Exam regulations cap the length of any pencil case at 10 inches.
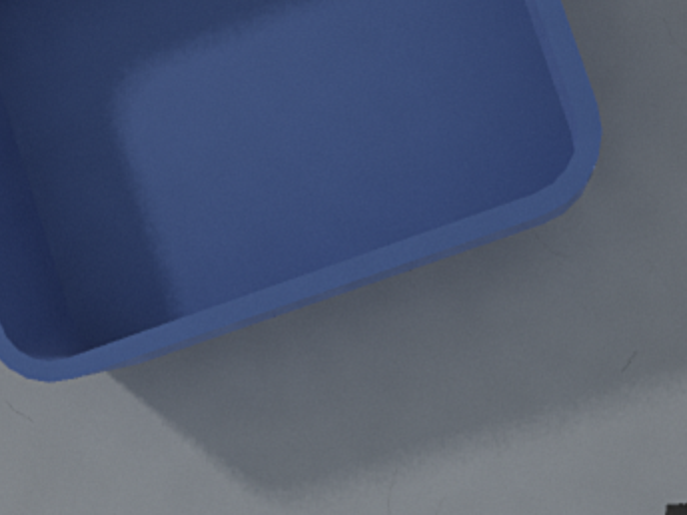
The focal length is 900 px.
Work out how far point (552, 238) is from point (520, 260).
0.4 inches
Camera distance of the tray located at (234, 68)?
10.3 inches
